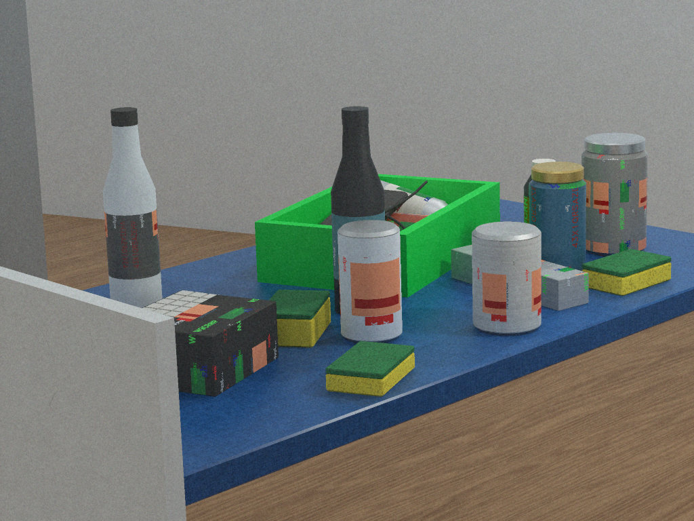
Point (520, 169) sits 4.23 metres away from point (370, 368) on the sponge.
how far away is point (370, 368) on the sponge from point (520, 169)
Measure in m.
Using the given value, 4.23 meters.

